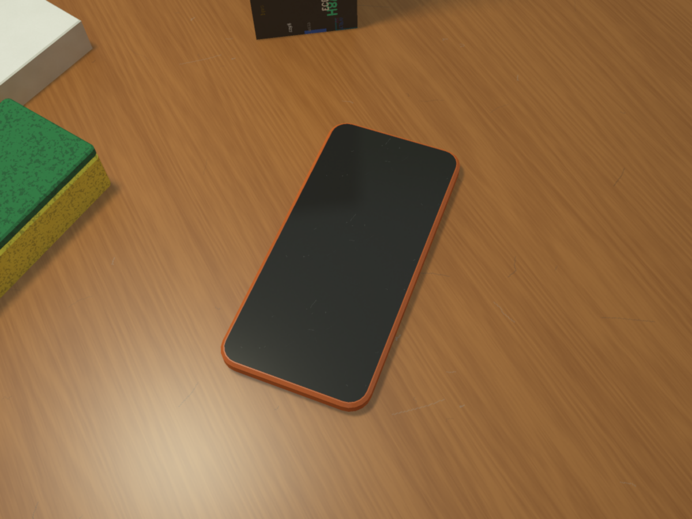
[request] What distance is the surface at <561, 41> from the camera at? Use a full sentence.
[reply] The distance between the lens and the surface at <561, 41> is 18.3 in.
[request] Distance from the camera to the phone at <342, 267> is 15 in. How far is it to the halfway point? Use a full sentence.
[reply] That would be 7.5 in.
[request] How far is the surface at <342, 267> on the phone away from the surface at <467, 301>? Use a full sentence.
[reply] Measured point to point, the surface at <342, 267> on the phone and the surface at <467, 301> are 2.5 in apart.
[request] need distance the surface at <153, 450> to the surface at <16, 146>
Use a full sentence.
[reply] The segment joining the surface at <153, 450> and the surface at <16, 146> has a length of 6.6 in.
